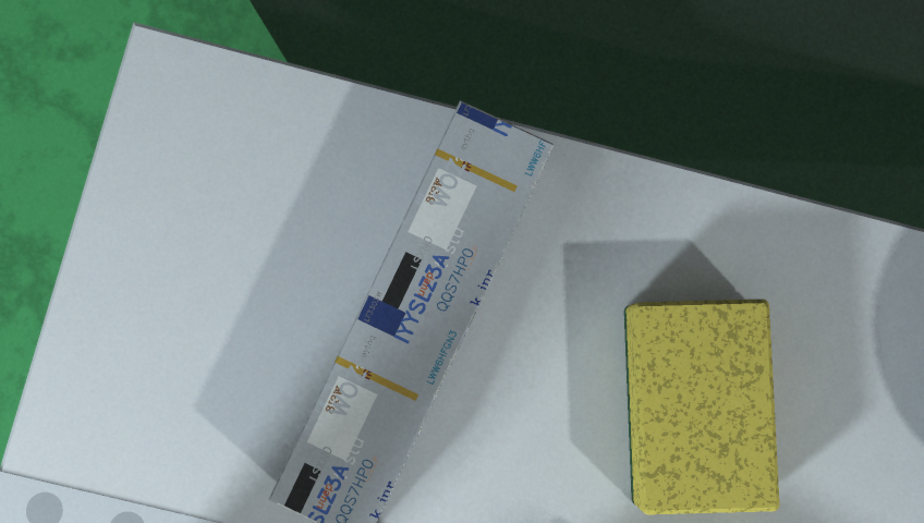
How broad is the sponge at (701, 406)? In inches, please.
2.5 inches.
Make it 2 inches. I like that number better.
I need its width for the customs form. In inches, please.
2.5 inches.
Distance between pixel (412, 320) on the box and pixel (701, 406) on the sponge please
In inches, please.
5.2 inches.
